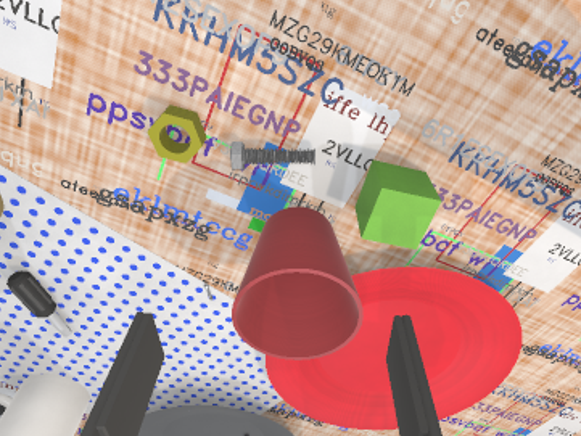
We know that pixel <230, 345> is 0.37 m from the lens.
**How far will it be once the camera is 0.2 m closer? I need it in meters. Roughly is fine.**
0.17

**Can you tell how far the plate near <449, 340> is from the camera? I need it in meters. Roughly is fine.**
0.36

